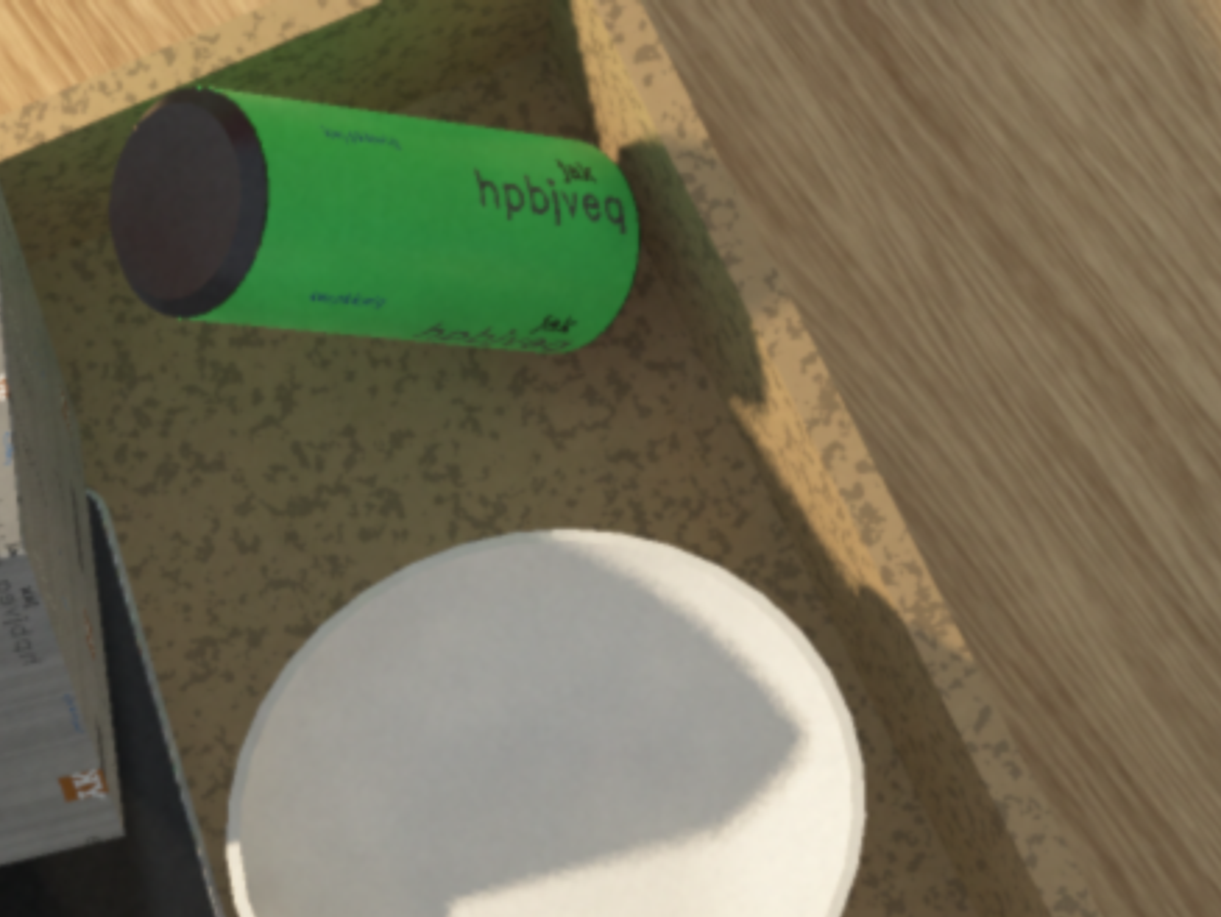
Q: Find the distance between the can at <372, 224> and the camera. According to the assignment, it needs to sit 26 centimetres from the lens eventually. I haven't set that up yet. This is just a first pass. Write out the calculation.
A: Actual size ≈ 5.1 cm
Edge pixels: (361, 332), (388, 117)
Size in pixels = √((388 − 361)² + (332 − 117)²) = 217 px
Focal length ≈ 4350 px
Distance = focal length × actual size / size in pixels = 4350 × 5.1 / 217 = 102.2 cm
